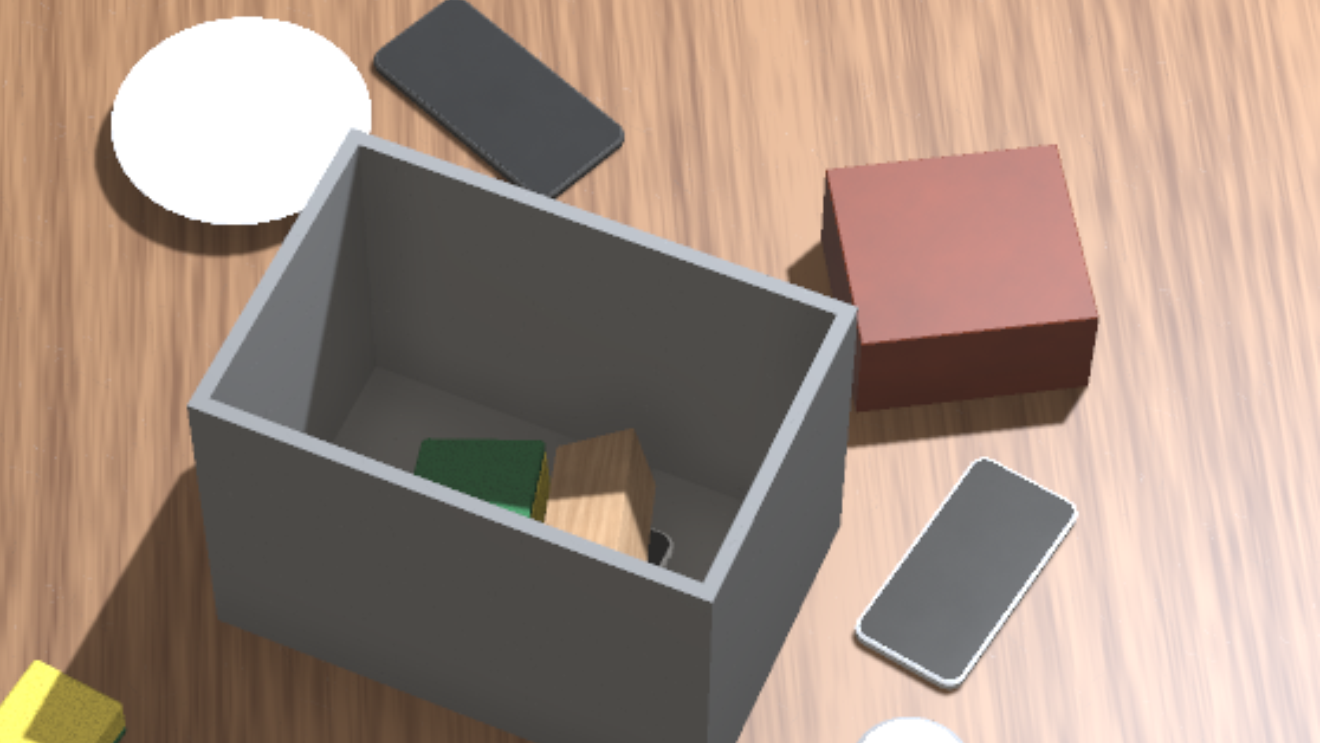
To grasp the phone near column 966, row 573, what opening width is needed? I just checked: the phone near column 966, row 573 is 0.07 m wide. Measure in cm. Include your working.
Actual size = 7.0 cm (your figure)
No estimate is needed, so the answer is 7.0 cm.
